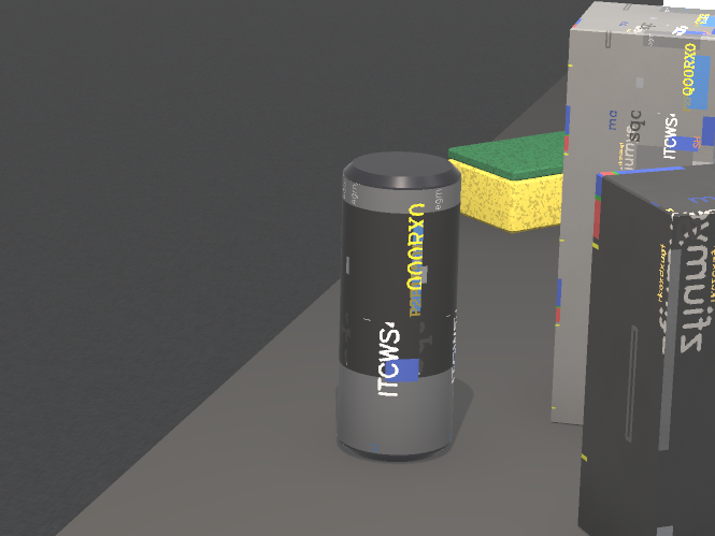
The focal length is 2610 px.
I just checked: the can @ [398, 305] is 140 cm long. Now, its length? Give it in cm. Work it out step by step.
140 cm can't be right, so I'll go by the picture.
Depth ≈ 118.0 cm
Edge pixels: (395, 461), (402, 152)
Size in pixels = √((402 - 395)² + (461 - 152)²) = 309 px
Real size = depth × size in pixels / focal length = 118.0 × 309 / 2610 = 14.0 cm
